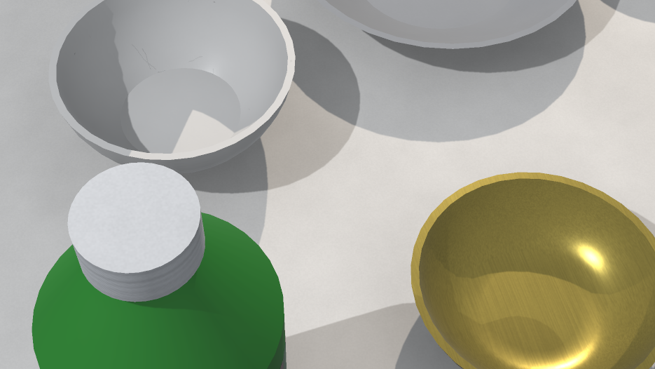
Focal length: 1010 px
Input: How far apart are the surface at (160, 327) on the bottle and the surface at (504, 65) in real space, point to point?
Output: 26.8 cm
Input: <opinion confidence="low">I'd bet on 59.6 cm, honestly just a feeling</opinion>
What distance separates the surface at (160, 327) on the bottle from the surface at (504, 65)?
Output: 26.8 cm
